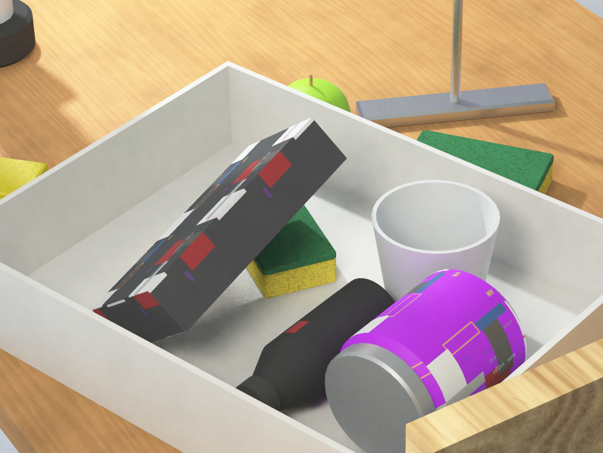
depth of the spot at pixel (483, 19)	1.77 meters.
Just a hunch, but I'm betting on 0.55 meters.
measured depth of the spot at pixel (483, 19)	1.77 meters.
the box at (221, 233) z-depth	1.34 meters.
